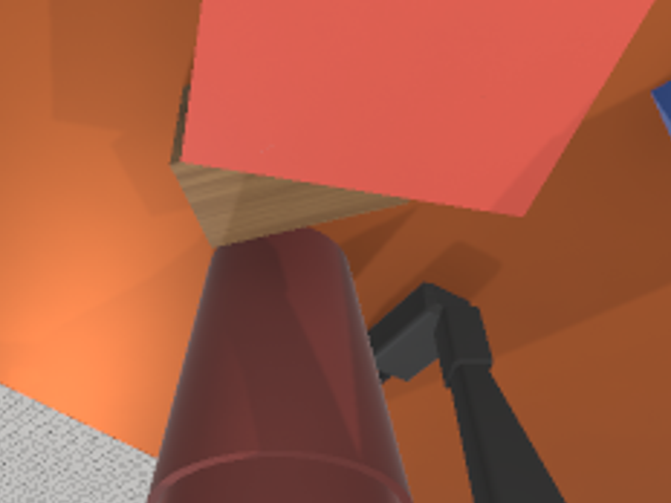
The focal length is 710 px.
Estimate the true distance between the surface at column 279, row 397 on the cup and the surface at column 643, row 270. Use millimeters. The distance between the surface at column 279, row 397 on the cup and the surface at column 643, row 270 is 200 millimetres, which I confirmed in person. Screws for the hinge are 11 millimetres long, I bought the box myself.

200

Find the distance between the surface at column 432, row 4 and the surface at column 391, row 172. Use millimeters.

42

